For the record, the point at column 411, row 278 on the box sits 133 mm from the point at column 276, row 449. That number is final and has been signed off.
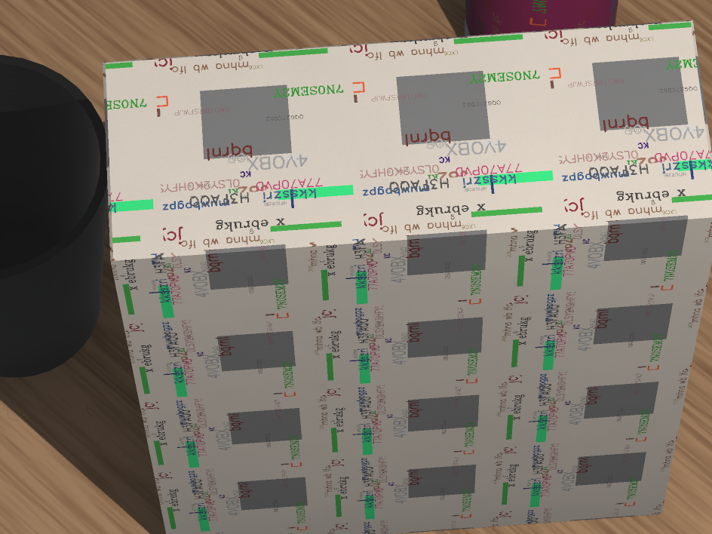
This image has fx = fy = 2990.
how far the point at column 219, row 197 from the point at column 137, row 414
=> 246 mm
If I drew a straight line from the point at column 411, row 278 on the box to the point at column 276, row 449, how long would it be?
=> 133 mm
